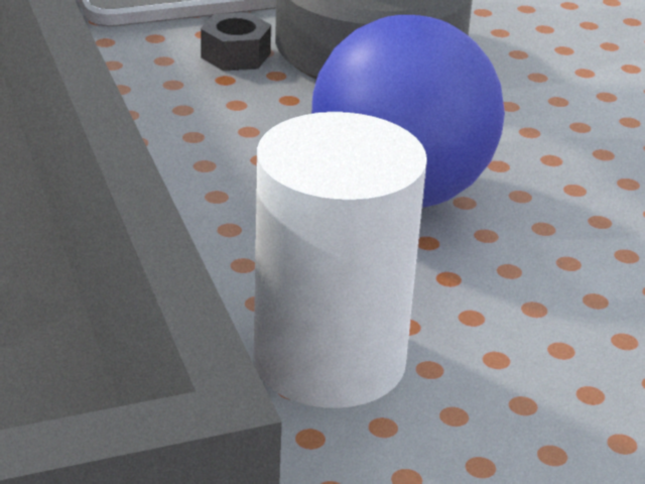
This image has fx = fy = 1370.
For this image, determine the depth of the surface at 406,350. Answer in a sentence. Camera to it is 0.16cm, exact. It looks closer to 40.2cm, so I'd double-check that 0.16cm.
